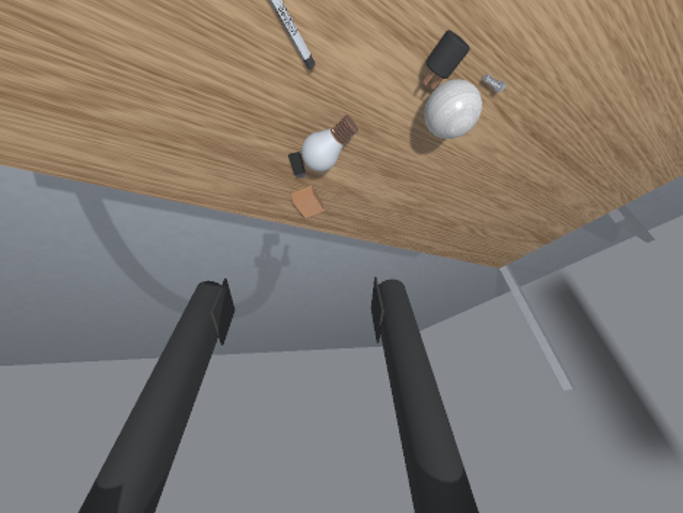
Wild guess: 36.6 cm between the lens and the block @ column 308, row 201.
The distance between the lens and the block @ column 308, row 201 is 48.7 cm.
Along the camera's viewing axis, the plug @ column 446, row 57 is 31.9 cm out.
